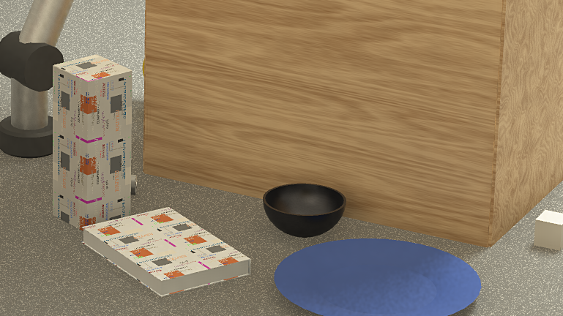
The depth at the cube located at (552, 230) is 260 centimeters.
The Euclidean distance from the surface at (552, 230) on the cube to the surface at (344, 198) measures 19 centimeters.
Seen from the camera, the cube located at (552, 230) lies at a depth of 260 centimeters.
